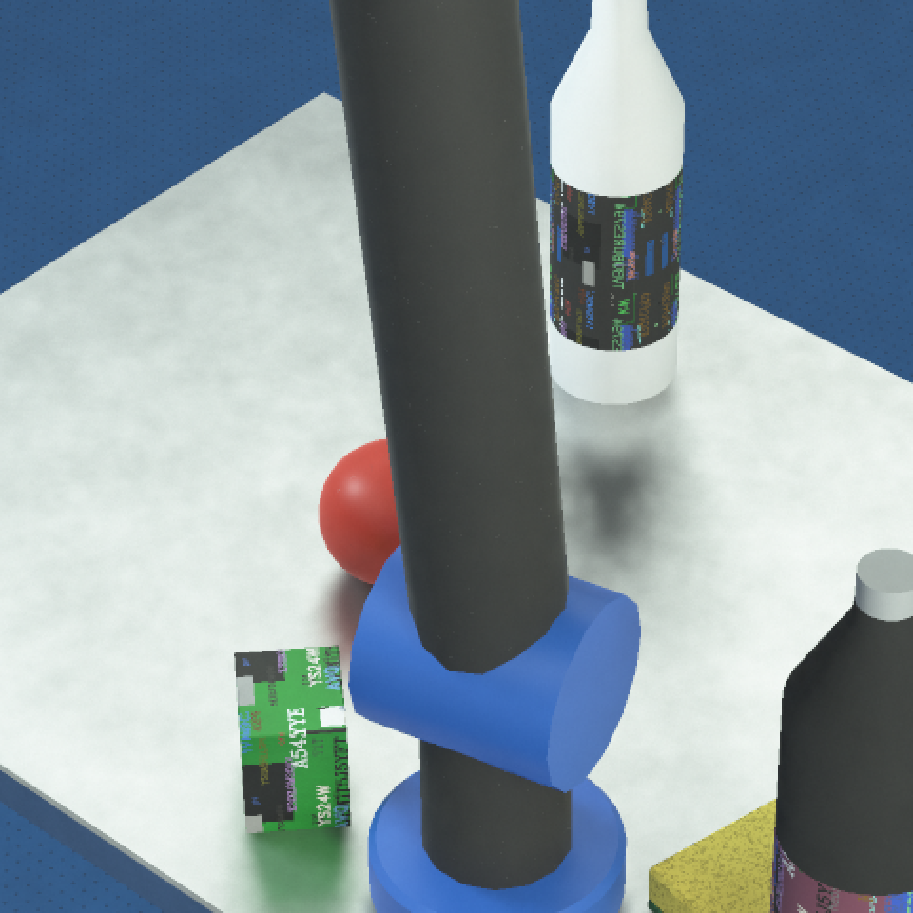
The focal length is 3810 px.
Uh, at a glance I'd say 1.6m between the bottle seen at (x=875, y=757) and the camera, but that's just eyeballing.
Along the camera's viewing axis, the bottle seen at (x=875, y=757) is 1.7m out.
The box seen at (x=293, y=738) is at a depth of 1.9m.
